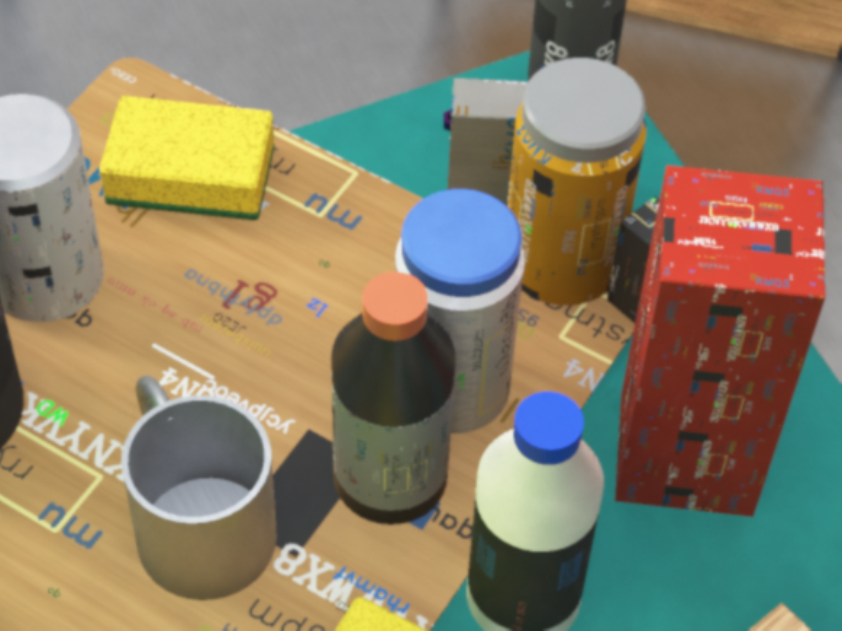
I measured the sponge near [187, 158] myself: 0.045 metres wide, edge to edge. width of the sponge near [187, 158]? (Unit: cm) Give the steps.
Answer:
Actual span ≈ 4.5 cm (as stated)
So the width is 4.5 cm.
